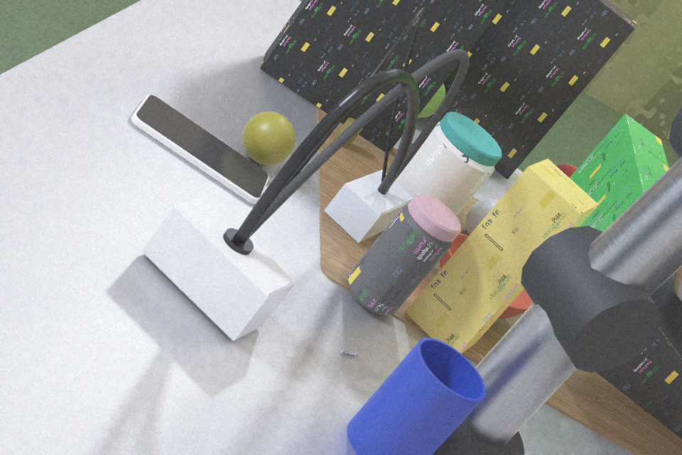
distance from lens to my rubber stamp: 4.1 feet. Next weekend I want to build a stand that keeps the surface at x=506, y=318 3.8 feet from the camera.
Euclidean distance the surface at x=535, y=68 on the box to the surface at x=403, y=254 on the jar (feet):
2.1
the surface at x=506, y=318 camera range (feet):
4.7
